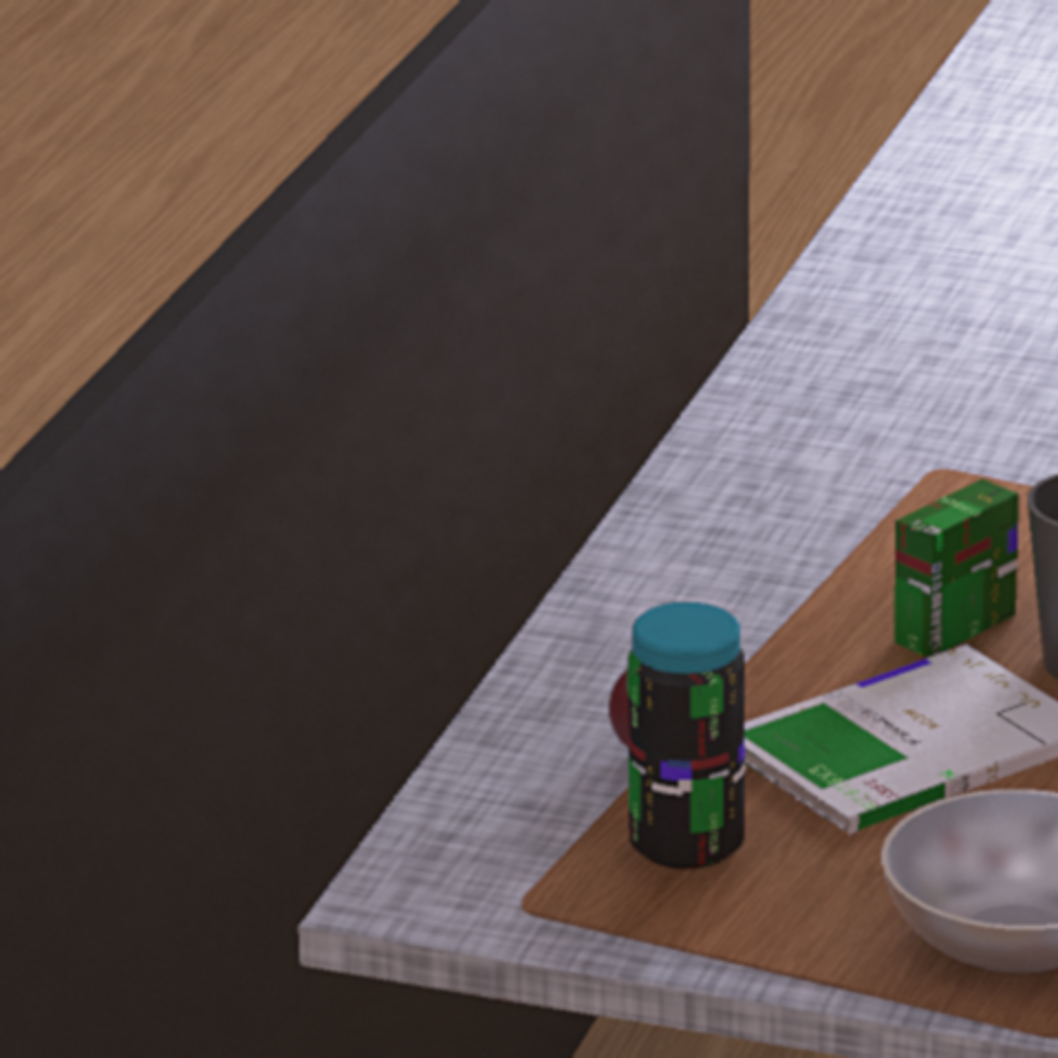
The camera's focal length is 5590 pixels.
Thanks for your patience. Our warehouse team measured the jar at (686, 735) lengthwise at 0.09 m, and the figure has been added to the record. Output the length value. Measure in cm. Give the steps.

True span = 9.0 cm (your figure)
Answer: 9.0 cm
